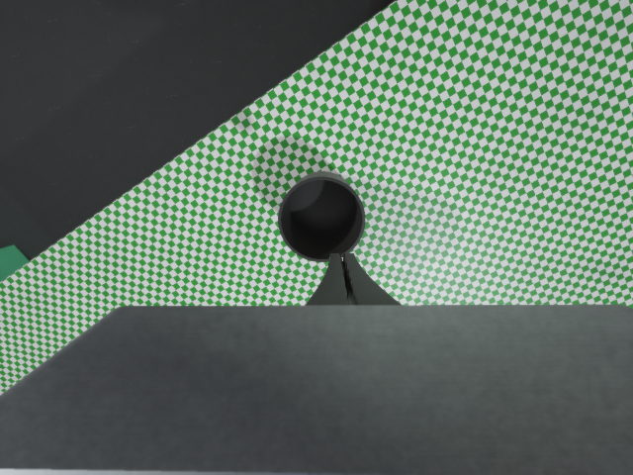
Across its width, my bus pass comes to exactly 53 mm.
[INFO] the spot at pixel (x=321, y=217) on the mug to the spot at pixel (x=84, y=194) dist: 1203 mm.
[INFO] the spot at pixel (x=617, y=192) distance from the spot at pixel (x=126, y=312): 480 mm.
